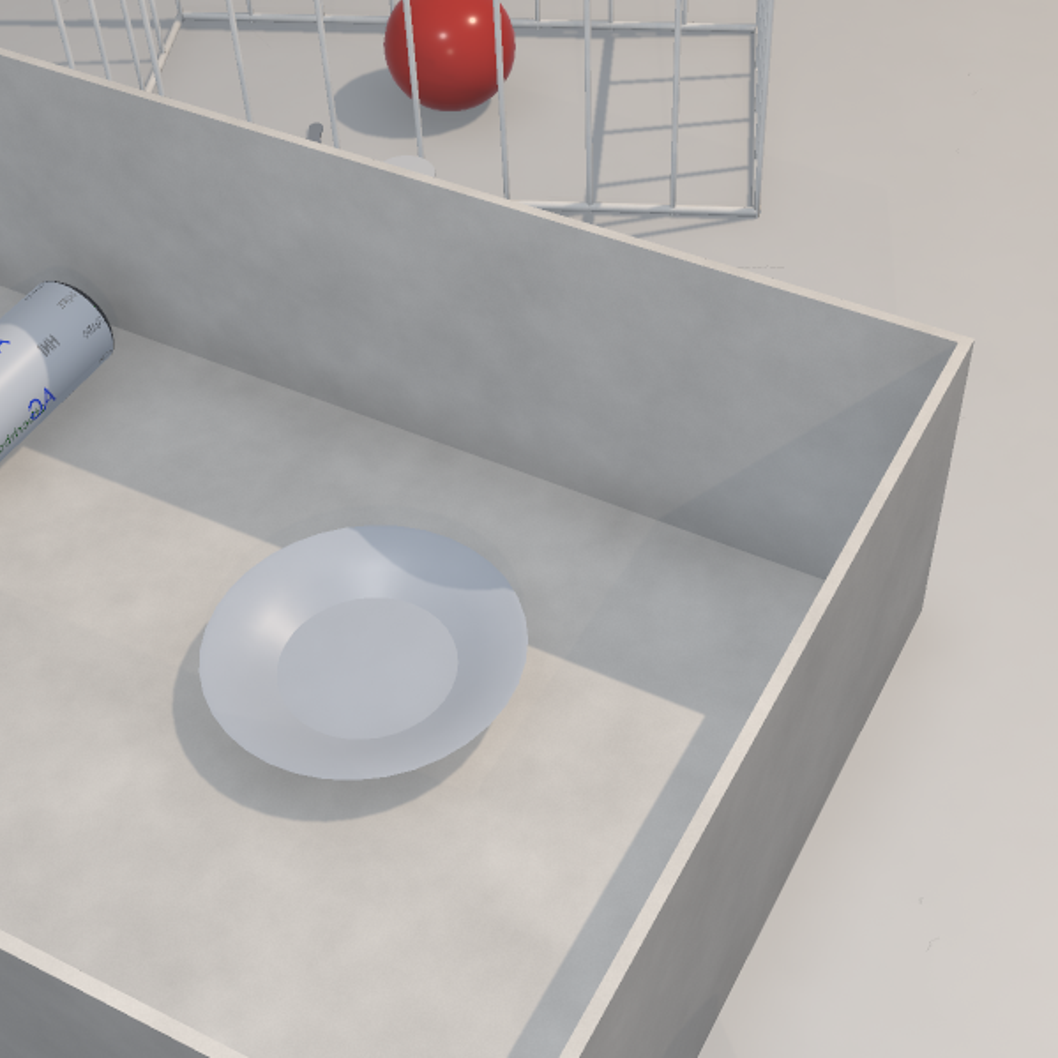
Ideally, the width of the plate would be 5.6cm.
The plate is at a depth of 82cm.
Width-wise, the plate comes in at 14.9cm.
